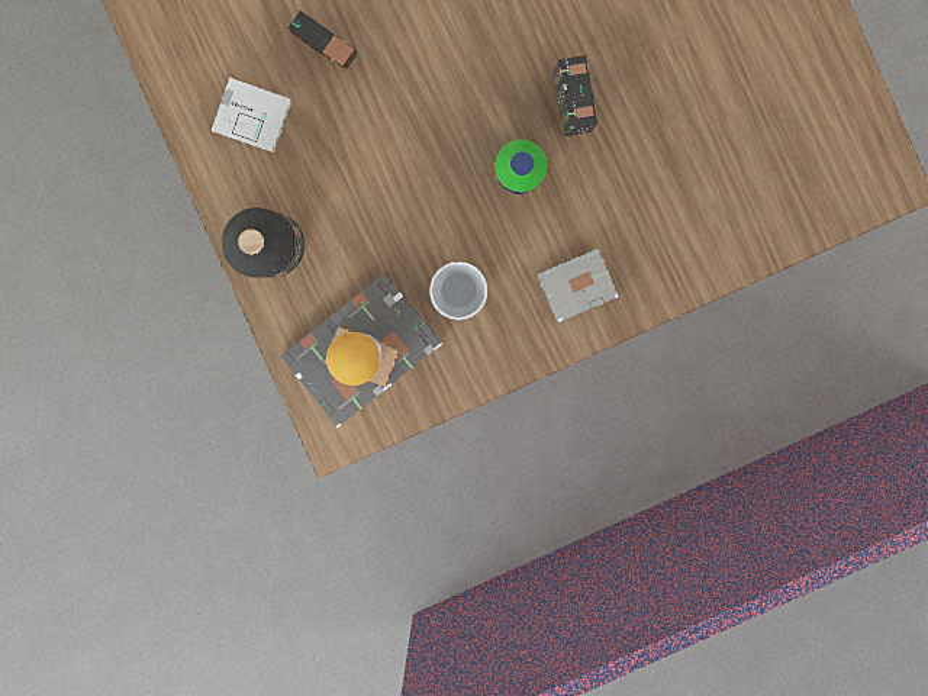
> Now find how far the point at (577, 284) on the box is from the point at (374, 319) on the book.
0.28 meters.
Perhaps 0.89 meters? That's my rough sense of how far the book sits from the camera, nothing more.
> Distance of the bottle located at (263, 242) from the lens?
2.76 meters.
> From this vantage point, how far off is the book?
3.05 meters.
